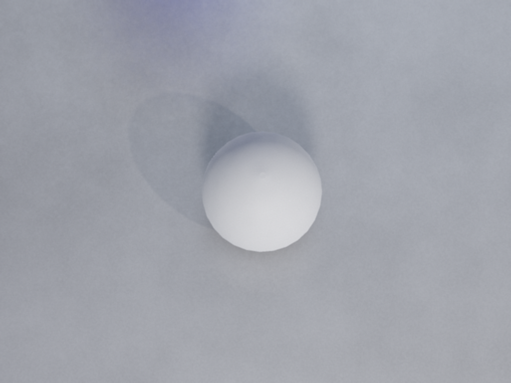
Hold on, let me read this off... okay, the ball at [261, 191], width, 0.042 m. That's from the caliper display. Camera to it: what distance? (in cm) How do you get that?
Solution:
Actual size = 4.2 cm, as given
Edge pixels: (219, 234), (304, 149)
Size in pixels = √((304 - 219)² + (234 - 149)²) = 120 px
Focal length ≈ 1030 px
Depth = focal length × actual size / size in pixels = 1030 × 4.2 / 120 = 36.0 cm
